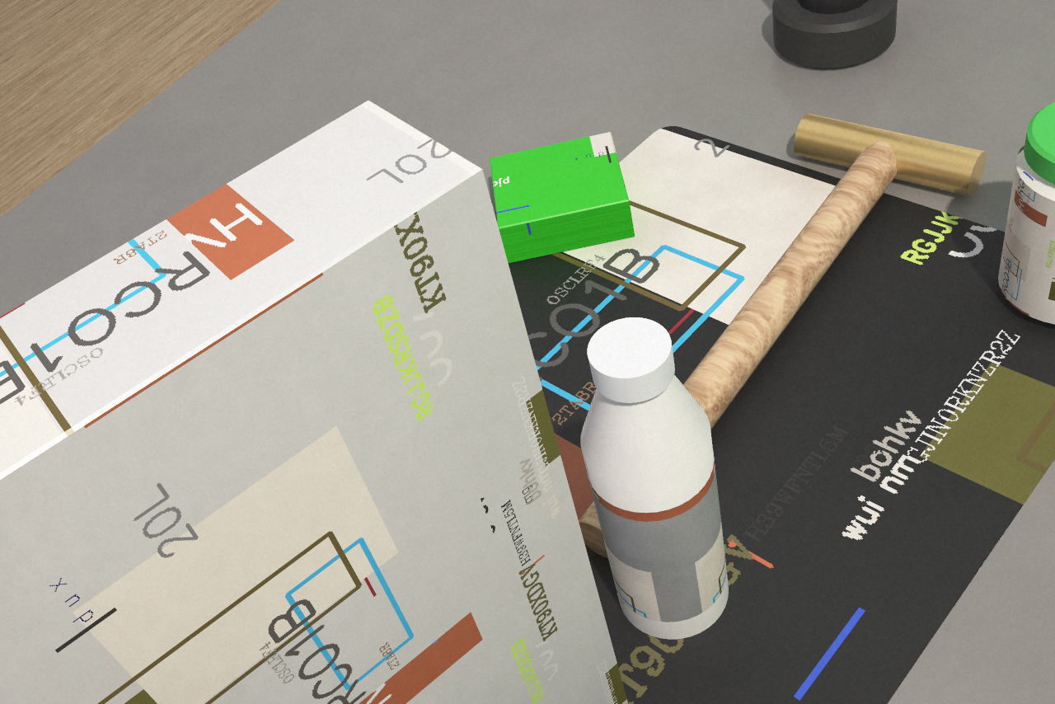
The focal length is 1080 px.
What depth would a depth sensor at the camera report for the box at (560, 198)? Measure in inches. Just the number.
26.2
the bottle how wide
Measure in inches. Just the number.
1.9
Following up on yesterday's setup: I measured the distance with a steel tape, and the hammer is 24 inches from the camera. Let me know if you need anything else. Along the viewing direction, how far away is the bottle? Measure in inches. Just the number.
16
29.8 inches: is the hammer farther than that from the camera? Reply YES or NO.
NO
